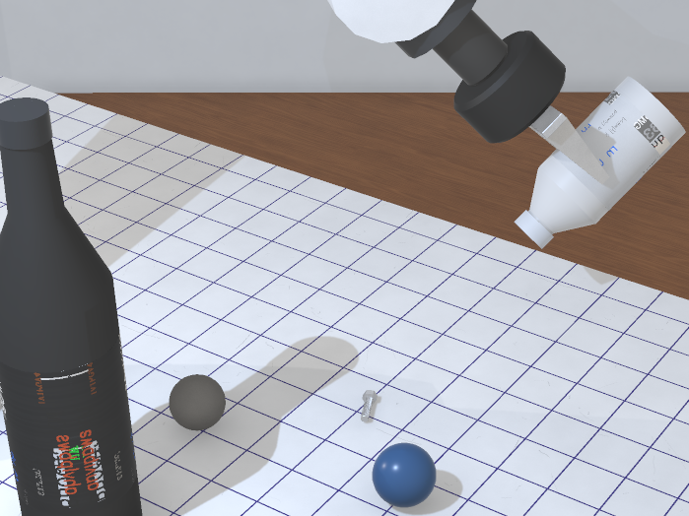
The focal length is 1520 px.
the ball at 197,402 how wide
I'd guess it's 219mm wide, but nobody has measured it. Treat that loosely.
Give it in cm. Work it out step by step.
Distance ≈ 106.6 cm
Edge pixels: (169, 402), (225, 402)
Size in pixels = 225 − 169 = 56 px
True size = distance × size in pixels ÷ focal length = 106.6 × 56 ÷ 1520 = 3.9 cm
